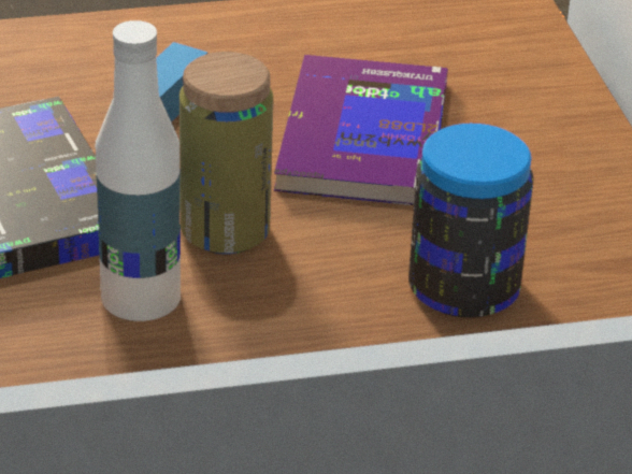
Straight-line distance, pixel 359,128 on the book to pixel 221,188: 7.8 inches.
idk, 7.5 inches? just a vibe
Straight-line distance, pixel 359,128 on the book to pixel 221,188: 7.8 inches.
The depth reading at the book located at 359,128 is 65.6 inches.
